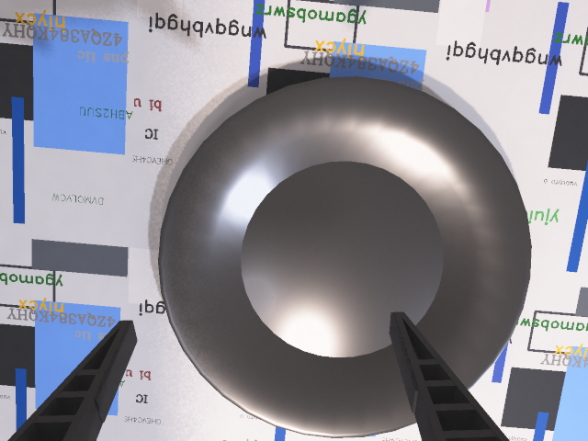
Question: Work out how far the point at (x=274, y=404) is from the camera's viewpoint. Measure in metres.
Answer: 0.297 m.

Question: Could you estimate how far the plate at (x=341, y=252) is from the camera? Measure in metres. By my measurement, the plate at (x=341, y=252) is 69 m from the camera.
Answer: Roughly 0.292 m. The 69 m figure must have the wrong number or unit.

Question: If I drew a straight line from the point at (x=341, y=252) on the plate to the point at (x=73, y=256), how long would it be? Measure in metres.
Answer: 0.169 m.

